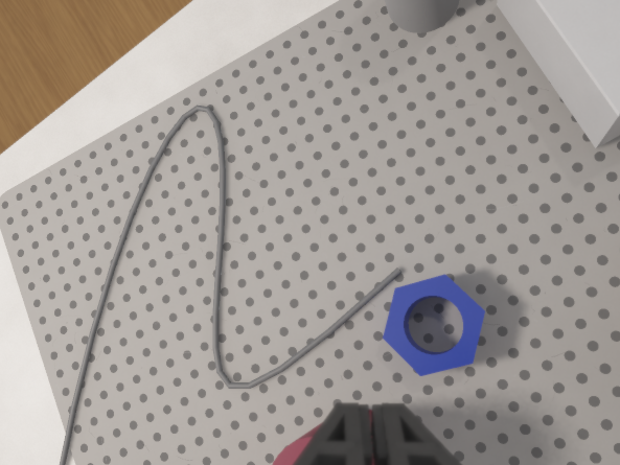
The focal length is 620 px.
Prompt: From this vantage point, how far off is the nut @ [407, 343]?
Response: 0.266 metres

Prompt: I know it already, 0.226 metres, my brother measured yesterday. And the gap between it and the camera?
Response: 0.226 metres

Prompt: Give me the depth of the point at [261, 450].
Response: 0.252 metres

